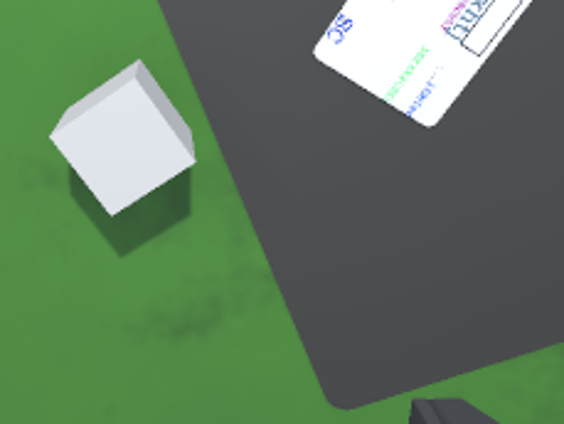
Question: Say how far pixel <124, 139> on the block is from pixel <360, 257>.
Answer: About 114 millimetres

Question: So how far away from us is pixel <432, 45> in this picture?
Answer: About 207 millimetres

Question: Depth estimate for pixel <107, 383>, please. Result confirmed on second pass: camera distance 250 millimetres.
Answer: 250 millimetres

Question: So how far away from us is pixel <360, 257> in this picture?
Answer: About 244 millimetres

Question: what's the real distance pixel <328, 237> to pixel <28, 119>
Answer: About 128 millimetres

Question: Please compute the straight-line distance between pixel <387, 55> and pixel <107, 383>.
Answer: About 180 millimetres

